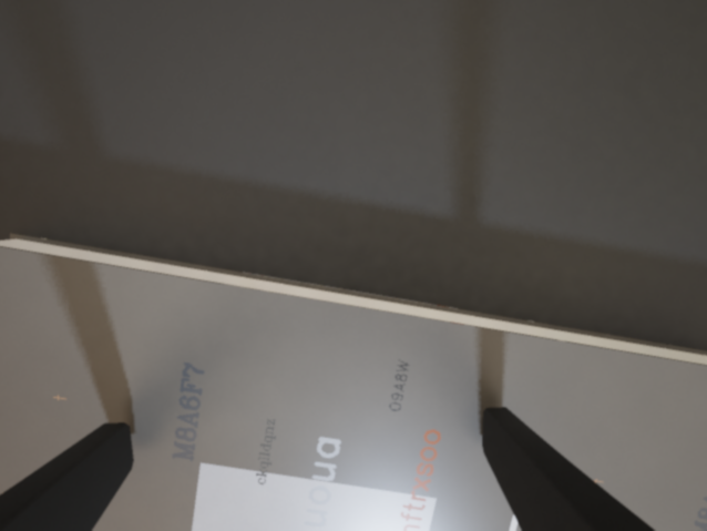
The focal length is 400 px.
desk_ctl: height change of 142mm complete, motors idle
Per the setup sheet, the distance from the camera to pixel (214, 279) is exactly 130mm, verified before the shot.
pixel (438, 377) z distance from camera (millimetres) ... 125
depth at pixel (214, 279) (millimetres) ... 130
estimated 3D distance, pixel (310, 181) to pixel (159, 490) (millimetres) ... 114
